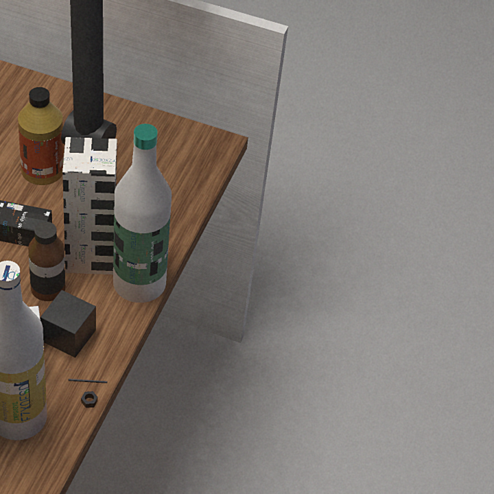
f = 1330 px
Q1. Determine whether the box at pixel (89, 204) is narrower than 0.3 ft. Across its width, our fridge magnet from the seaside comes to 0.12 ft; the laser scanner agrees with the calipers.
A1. Yes.

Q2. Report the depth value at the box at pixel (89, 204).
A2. About 5.9 ft from the camera.

